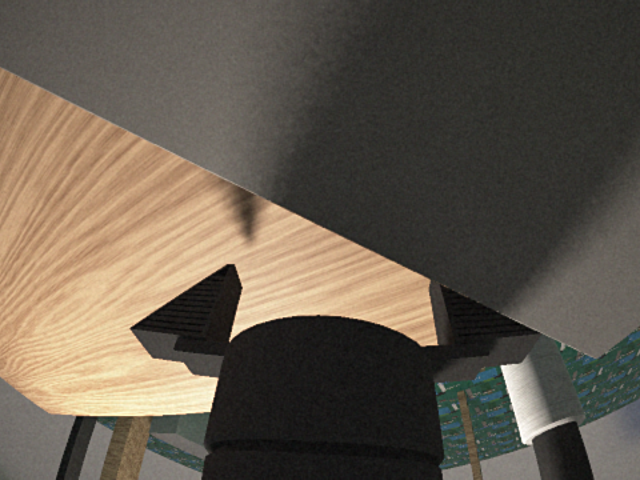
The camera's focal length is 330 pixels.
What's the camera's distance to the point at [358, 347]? 0.081 metres
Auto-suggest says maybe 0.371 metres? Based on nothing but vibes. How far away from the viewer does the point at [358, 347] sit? 0.081 metres
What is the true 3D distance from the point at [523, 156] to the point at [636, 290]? 0.083 metres
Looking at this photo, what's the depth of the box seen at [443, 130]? 0.057 metres
